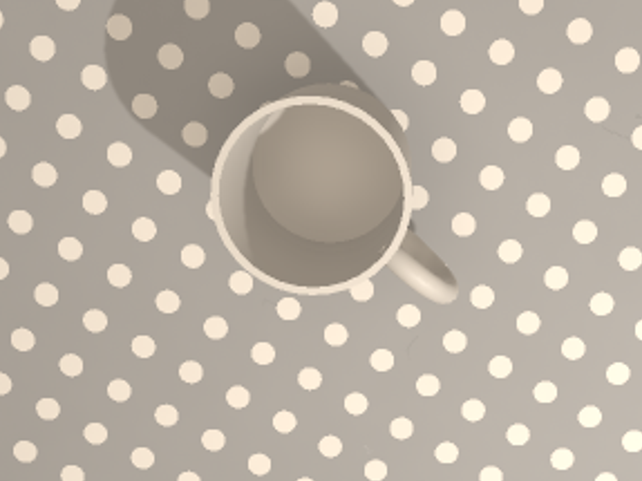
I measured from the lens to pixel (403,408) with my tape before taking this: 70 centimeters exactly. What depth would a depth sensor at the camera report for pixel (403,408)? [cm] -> 70 centimeters
